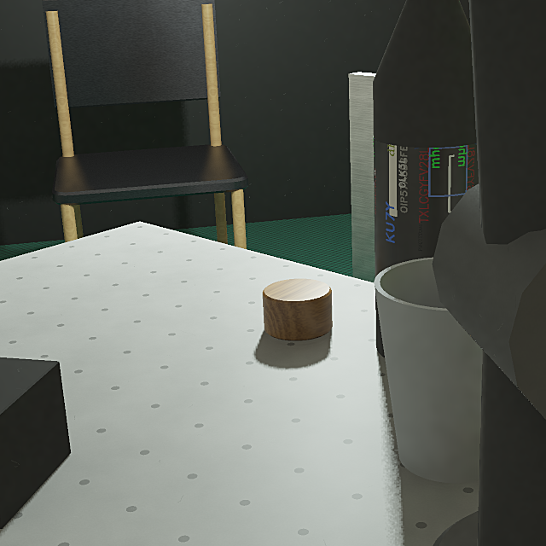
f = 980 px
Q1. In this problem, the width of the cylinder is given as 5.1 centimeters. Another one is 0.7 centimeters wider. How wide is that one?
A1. 5.8 centimeters

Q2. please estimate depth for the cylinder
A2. 72.6 centimeters

